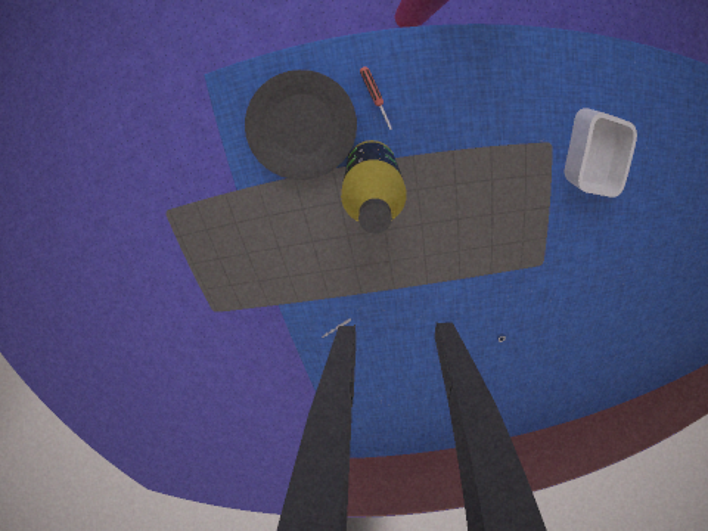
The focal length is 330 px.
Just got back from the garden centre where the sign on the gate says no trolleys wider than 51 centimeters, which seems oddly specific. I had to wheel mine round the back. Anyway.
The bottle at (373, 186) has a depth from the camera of 31 centimeters.
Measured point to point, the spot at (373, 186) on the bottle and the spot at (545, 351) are 63 centimeters apart.
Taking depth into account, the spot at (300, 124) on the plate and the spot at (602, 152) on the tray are 49 centimeters apart.
